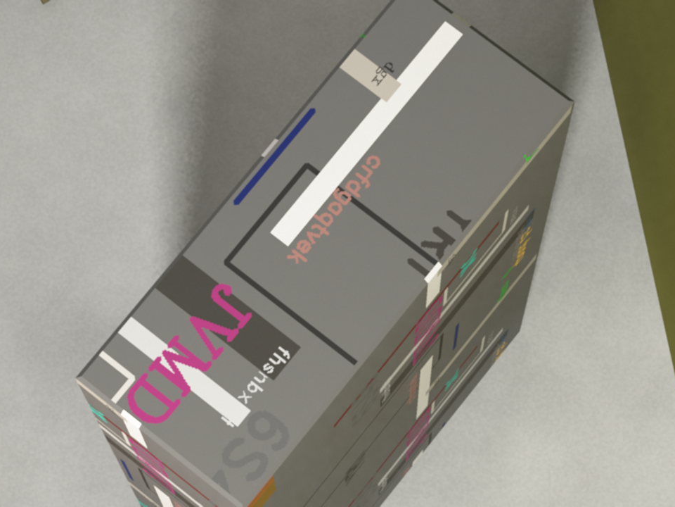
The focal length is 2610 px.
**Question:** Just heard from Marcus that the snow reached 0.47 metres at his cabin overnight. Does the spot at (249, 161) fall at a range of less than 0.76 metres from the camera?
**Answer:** Yes

